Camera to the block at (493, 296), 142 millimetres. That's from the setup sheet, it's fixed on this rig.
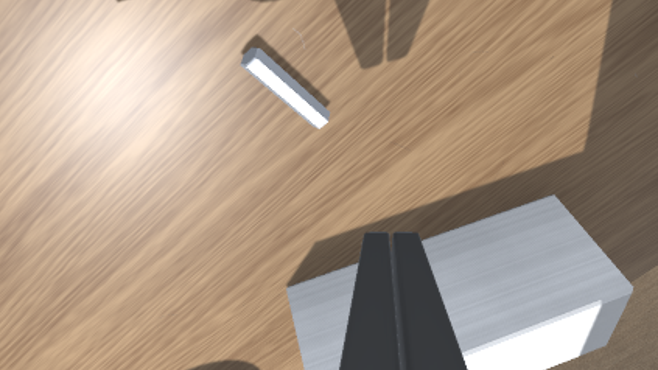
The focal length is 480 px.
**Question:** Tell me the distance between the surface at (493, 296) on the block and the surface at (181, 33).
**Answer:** 111 millimetres

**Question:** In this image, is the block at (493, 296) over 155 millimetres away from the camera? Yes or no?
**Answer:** No.

